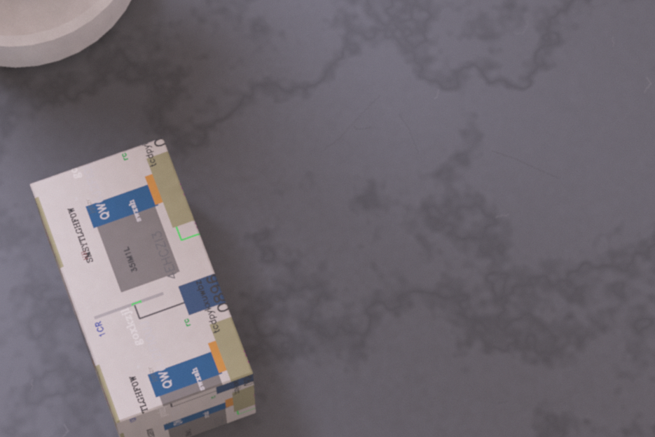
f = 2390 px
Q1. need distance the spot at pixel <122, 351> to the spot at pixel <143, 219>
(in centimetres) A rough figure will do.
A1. 6 centimeters

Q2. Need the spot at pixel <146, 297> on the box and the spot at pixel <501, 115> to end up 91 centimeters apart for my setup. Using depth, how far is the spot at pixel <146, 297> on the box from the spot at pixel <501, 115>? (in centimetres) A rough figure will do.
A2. 22 centimeters

